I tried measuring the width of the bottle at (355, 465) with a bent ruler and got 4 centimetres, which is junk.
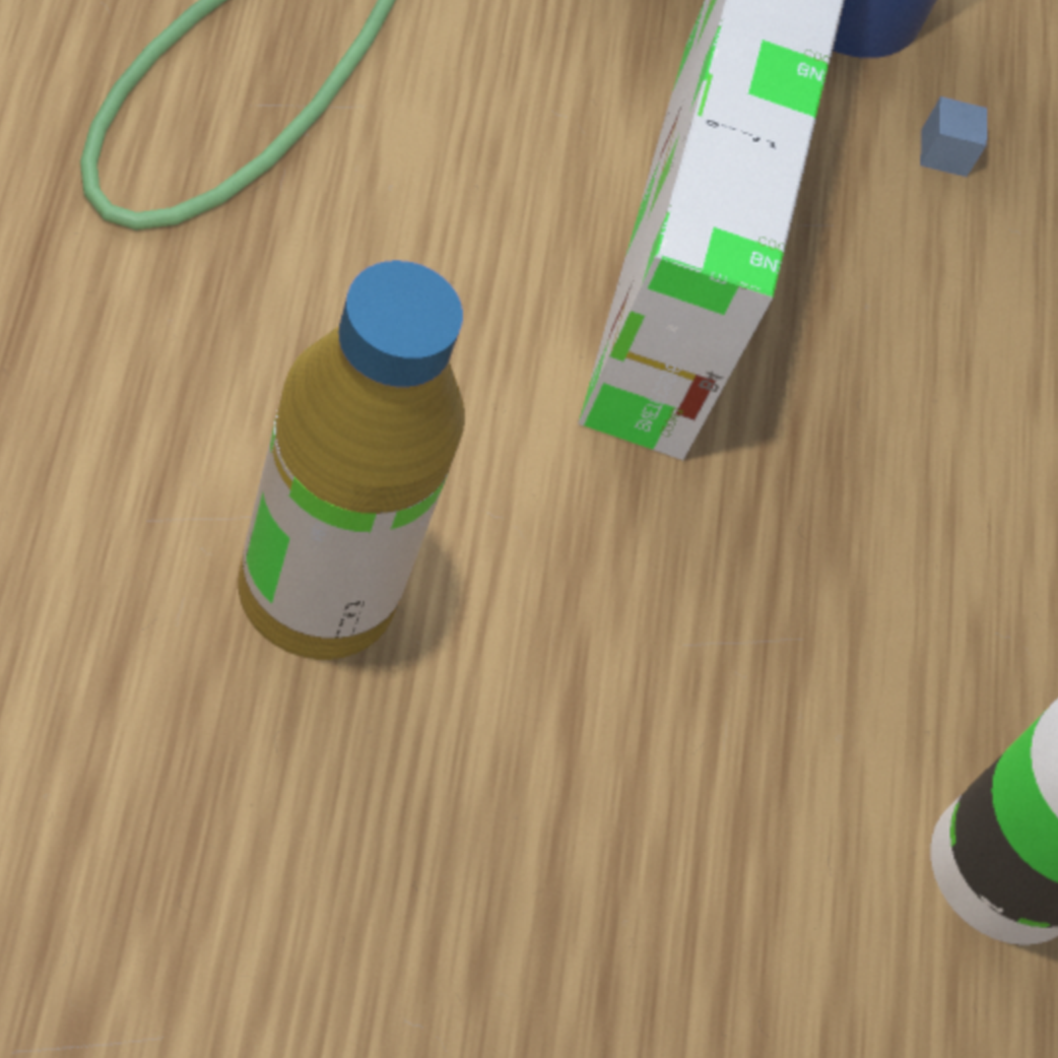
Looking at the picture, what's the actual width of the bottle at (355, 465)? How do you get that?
Depth ~ 59.5 cm
Endpoints: (272, 431), (442, 488)
Apparent size = sqrt((442 - 272)**2 + (488 - 431)**2) = 179 px
Focal length ~ 2210 px
Physical size = depth * apparent size / focal length = 59.5 * 179 / 2210 = 4.8 cm
